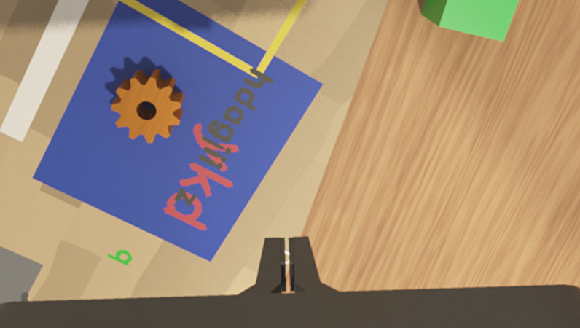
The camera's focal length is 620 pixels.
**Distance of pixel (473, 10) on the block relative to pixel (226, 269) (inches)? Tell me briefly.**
Roughly 6.7in.

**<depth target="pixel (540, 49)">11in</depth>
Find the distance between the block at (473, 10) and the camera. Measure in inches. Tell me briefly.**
9.6in.

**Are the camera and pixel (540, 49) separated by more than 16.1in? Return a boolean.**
false

